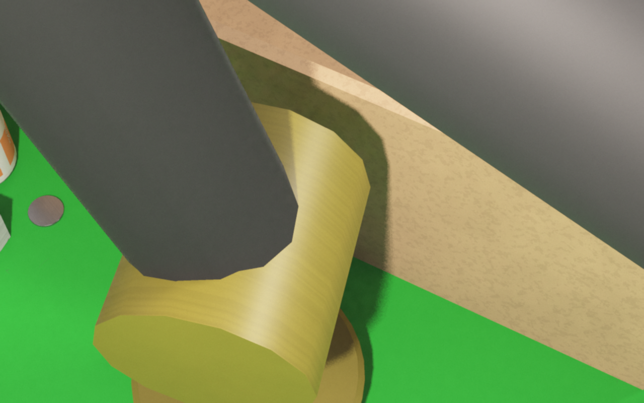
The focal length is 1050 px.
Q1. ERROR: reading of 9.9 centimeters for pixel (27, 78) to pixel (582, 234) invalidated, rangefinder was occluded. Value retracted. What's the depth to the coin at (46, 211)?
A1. 70.1 centimeters

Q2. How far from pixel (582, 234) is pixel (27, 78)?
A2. 31.9 centimeters

